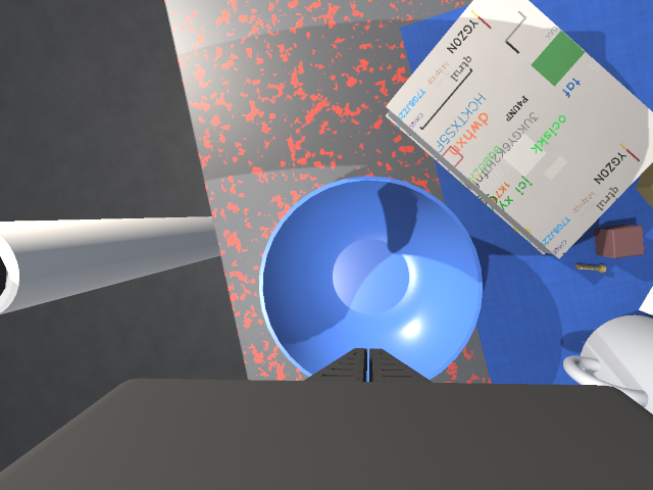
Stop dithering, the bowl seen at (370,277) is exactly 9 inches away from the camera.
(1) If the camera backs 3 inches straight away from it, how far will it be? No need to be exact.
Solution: Going by the figure you gave, it's 12 inches.
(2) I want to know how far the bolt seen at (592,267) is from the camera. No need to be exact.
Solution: It's 8 inches away.
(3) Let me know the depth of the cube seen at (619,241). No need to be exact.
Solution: It's 7 inches away.
